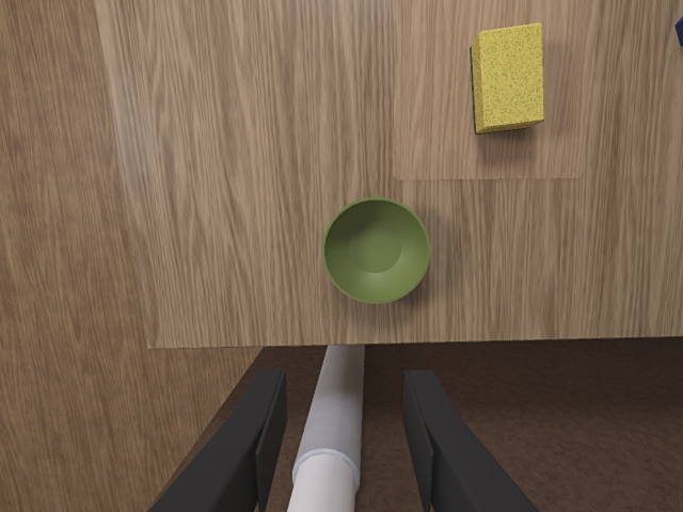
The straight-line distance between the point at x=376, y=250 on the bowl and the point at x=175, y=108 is 290 millimetres.
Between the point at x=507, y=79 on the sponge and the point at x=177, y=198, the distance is 392 millimetres.
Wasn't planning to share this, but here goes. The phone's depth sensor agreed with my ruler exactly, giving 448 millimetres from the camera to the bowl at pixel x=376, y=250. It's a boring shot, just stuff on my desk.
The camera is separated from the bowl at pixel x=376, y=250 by 448 millimetres.
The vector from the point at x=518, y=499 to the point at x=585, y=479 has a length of 596 millimetres.
